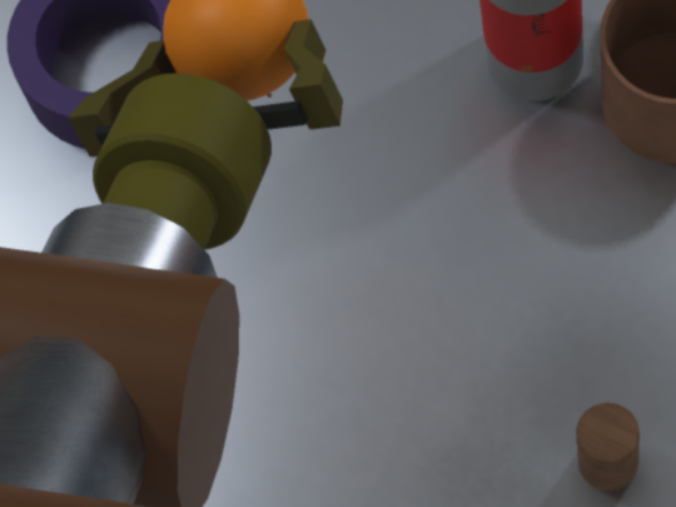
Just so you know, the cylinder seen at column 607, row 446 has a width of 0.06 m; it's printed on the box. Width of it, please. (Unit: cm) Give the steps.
True span = 6.0 cm (as stated)
So the width is 6.0 cm.
